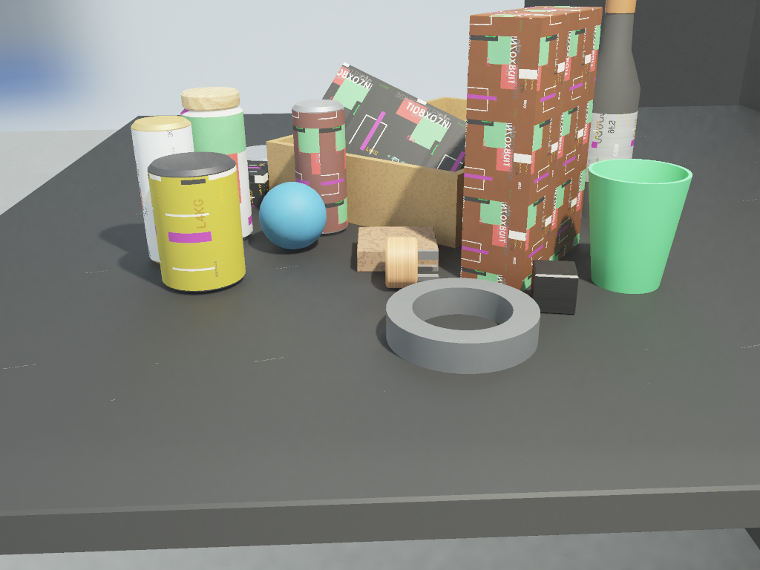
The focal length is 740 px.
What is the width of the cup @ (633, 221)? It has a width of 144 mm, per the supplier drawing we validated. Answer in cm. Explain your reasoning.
True size = 14.4 cm (as stated)
There's nothing to calculate: the width is 14.4 cm.
